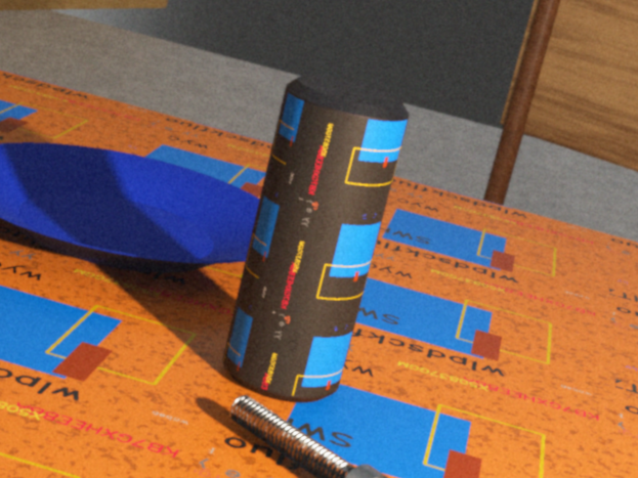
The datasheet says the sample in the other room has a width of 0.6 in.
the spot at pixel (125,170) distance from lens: 33.9 in
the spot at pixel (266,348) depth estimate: 24.3 in
